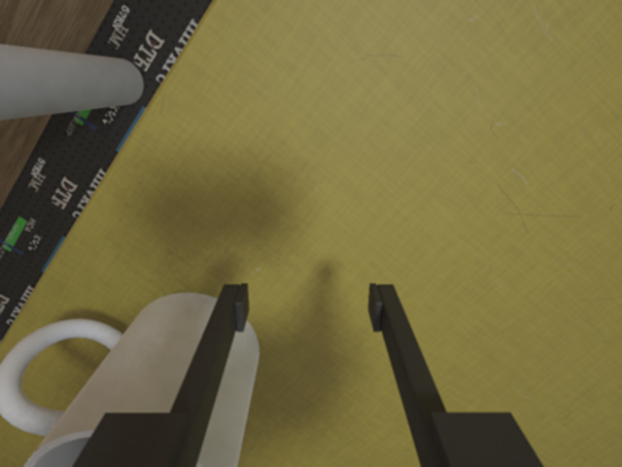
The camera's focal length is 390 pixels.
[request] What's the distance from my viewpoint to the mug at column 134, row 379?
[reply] 169 mm.
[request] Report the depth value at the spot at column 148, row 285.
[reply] 237 mm.
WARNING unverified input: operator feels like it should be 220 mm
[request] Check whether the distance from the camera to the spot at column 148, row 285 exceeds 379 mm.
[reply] No.
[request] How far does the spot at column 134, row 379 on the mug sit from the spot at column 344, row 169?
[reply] 142 mm.
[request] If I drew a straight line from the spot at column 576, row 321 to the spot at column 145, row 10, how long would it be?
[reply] 870 mm.
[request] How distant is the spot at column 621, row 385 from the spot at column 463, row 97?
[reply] 224 mm.
